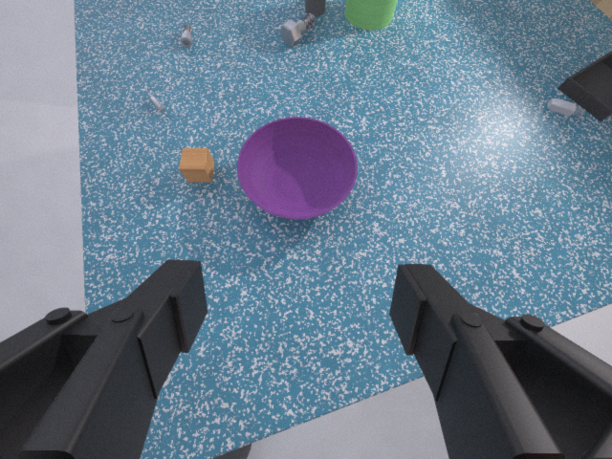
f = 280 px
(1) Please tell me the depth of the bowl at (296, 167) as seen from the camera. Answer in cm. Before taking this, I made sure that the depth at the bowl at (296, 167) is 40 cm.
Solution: 40 cm
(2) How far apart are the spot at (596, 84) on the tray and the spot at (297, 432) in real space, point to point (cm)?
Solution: approx. 106 cm
